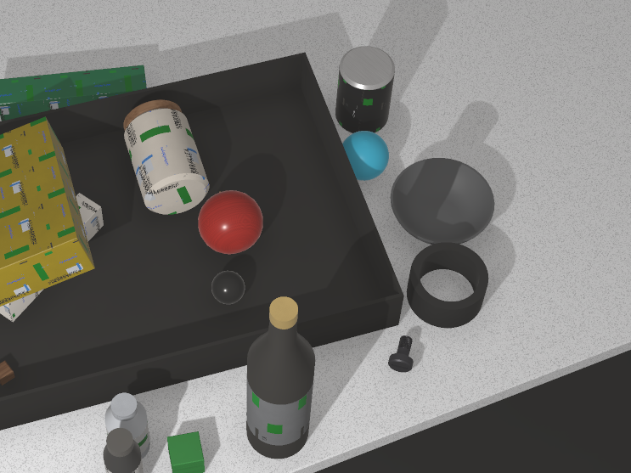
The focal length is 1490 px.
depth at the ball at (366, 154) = 1.96 m
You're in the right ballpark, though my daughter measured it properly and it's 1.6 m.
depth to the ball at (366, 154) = 1.6 m
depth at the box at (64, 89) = 1.65 m
